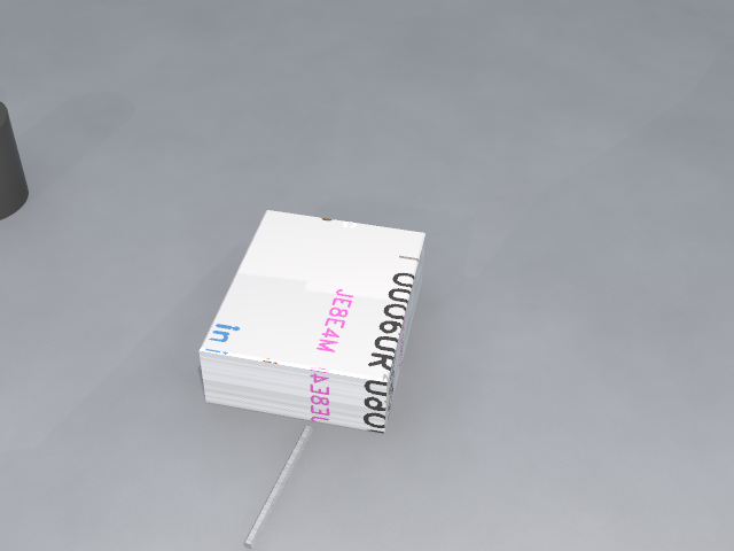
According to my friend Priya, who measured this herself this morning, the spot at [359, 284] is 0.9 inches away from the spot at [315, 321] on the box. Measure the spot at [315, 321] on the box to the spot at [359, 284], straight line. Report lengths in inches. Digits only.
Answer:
0.9
